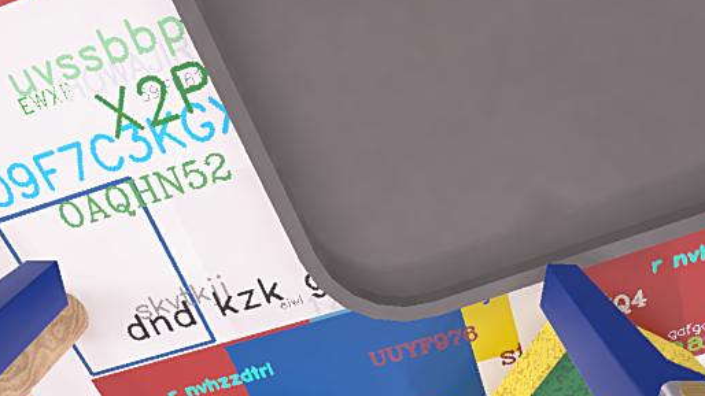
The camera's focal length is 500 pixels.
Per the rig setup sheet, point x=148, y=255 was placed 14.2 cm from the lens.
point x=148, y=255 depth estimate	14.2 cm
